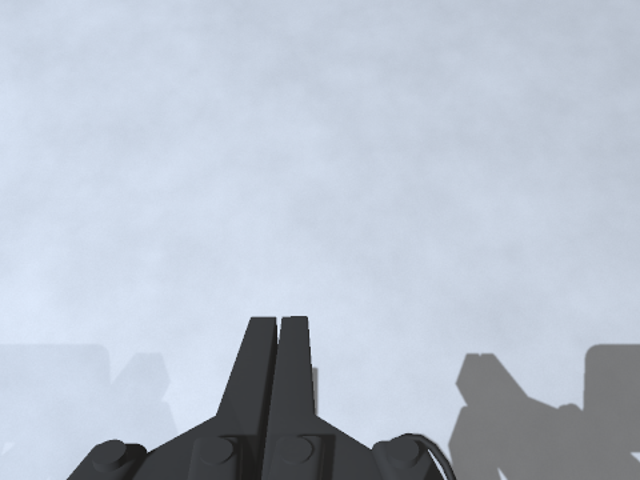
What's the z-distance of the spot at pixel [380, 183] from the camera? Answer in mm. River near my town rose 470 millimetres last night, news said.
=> 318 millimetres
